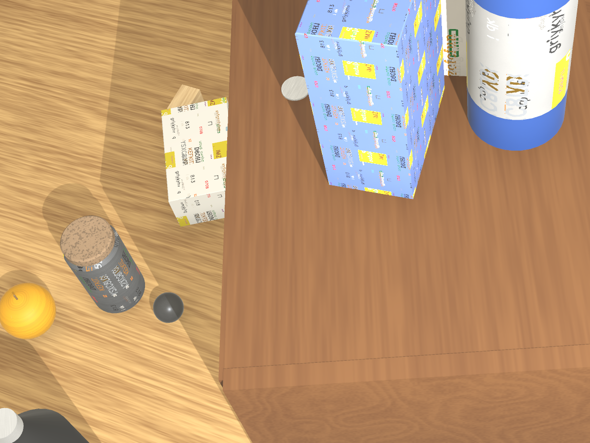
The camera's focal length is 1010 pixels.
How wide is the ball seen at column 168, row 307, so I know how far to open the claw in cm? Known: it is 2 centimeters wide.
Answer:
2 centimeters.
